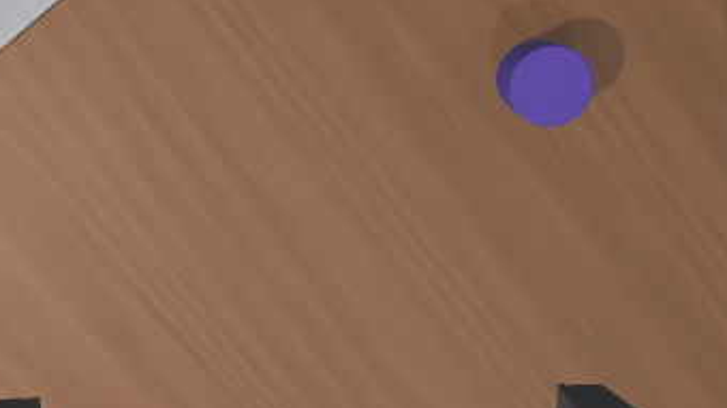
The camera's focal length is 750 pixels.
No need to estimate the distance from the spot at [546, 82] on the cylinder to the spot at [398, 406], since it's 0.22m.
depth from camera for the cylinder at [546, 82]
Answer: The camera is 0.397m from the cylinder at [546, 82].
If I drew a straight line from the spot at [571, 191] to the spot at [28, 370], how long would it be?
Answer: It comes to 0.348m.
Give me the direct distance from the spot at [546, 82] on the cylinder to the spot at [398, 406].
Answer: According to the information above, 0.22m.
